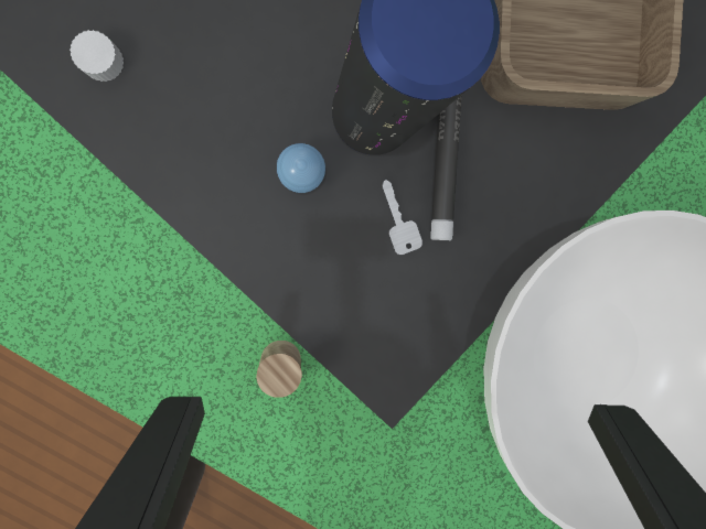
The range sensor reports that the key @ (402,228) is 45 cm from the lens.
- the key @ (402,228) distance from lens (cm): 45
